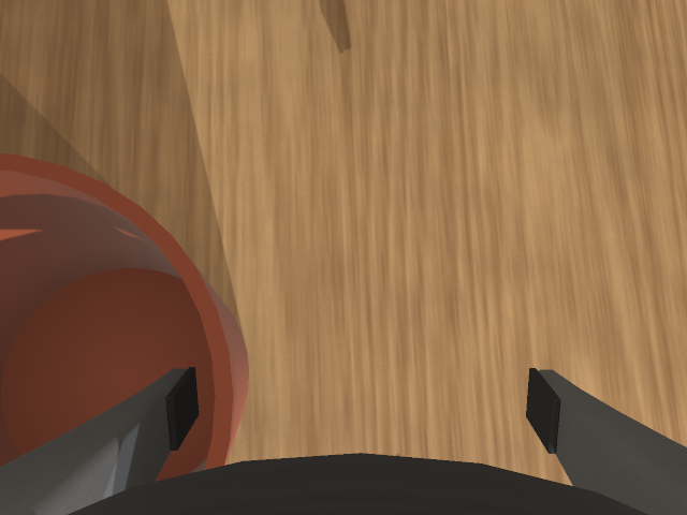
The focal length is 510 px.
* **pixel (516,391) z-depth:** 20.5 cm
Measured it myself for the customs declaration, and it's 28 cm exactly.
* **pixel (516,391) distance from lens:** 28 cm
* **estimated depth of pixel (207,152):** 27.7 cm
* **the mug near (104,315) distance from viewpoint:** 24.9 cm
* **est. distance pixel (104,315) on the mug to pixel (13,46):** 15.6 cm
